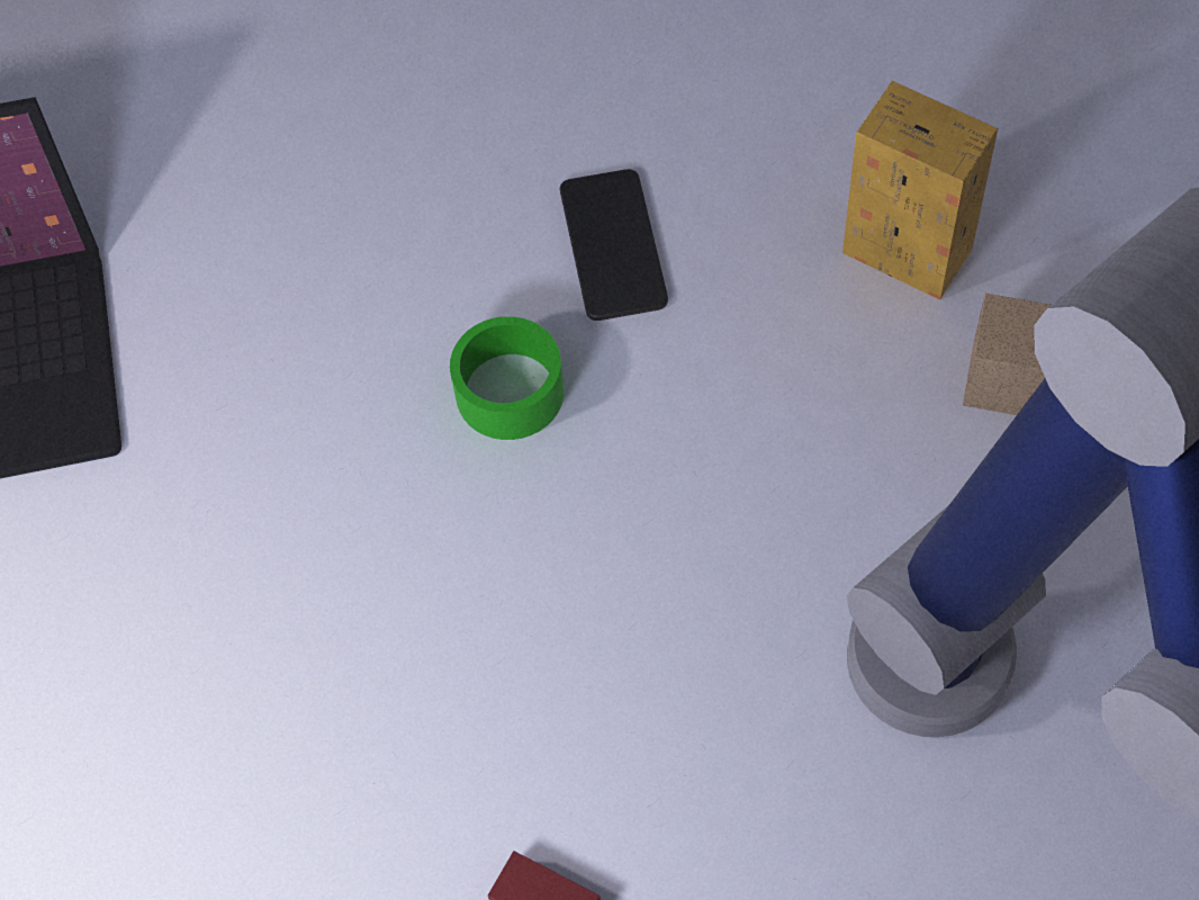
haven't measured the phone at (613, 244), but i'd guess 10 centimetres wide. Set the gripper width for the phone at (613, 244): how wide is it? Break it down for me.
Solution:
Distance from the camera ≈ 177.0 cm
Opposite edges: (574, 253), (653, 235)
Apparent size = √((653 - 574)² + (253 - 235)²) = 81 px
Focal length ≈ 2000 px
Actual size = distance from the camera · apparent size / focal length = 177.0 · 81 / 2000 = 7.2 cm
